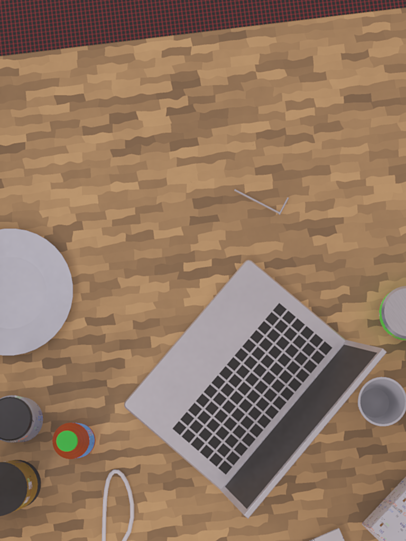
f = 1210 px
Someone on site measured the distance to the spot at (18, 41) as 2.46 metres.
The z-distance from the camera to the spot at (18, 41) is 2.46 metres.
